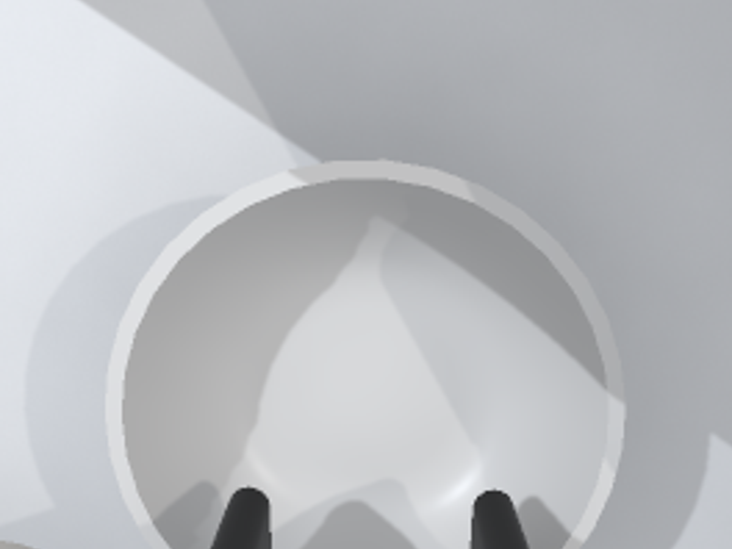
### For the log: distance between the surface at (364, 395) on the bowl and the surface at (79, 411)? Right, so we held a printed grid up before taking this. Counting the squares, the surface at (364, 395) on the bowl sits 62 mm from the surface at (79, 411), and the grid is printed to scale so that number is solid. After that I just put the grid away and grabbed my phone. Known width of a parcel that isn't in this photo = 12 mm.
62 mm.

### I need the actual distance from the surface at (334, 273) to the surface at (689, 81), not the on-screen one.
78 mm.

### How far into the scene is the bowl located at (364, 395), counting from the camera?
175 mm.

